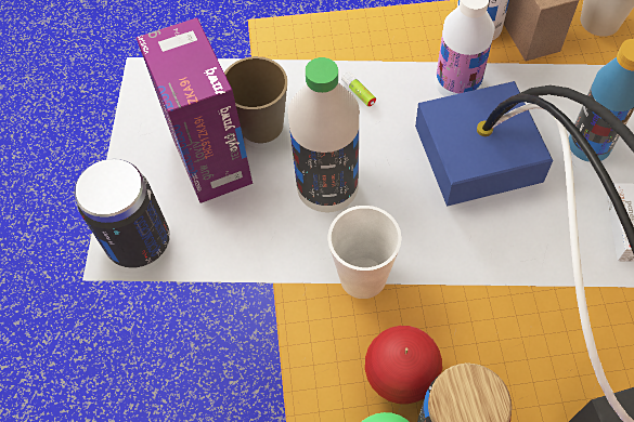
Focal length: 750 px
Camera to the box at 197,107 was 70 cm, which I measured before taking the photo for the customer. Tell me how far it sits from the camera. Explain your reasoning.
Distance ≈ 70.0 cm (given)
No estimate is needed, so the answer is 70.0 cm.
